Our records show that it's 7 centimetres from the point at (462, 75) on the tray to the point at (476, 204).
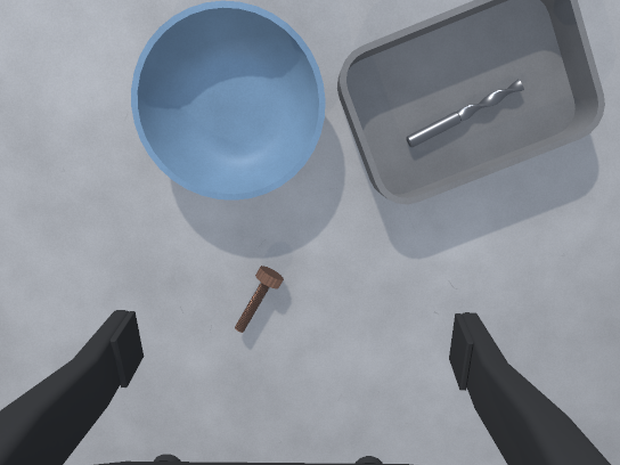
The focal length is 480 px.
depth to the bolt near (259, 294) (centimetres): 26
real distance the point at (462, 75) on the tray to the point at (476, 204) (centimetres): 7
